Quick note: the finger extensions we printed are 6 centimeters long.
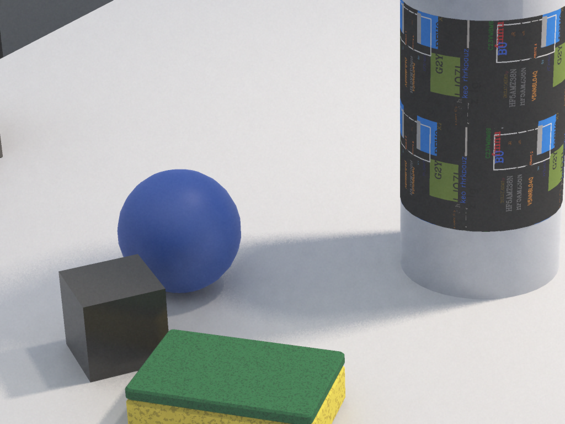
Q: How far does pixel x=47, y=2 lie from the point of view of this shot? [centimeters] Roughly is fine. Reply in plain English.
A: Roughly 368 centimeters from the viewpoint.
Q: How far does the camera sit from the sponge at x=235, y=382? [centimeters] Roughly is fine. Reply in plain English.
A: Roughly 71 centimeters from the viewpoint.
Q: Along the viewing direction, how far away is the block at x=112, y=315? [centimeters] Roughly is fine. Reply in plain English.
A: The camera is 75 centimeters from the block at x=112, y=315.
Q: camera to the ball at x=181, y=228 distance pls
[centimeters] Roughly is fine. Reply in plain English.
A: It's roughly 80 centimeters from the lens.
